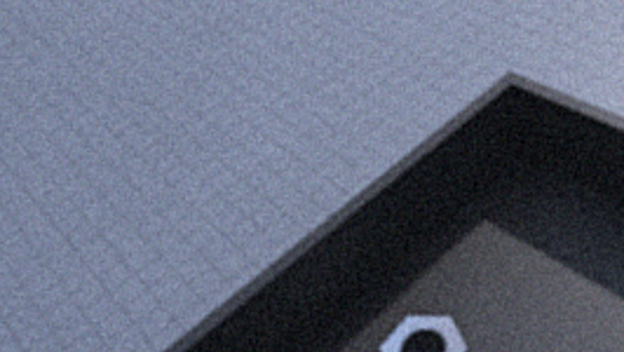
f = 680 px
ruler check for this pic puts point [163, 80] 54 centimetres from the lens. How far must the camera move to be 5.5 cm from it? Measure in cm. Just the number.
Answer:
48.5
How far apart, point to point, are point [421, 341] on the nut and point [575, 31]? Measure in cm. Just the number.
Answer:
25.6
